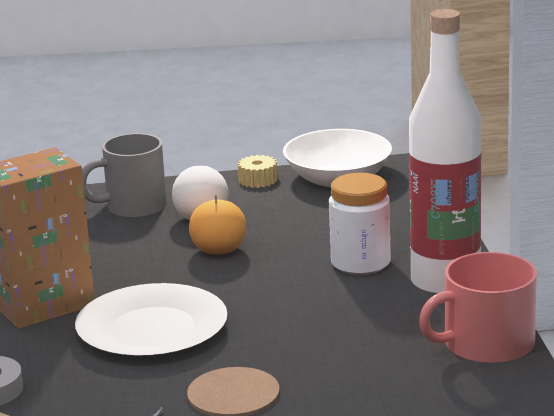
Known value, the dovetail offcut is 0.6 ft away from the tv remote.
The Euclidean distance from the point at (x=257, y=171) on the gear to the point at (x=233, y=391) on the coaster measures 1.6 ft.
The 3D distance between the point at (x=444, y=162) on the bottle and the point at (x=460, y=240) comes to 0.3 ft.
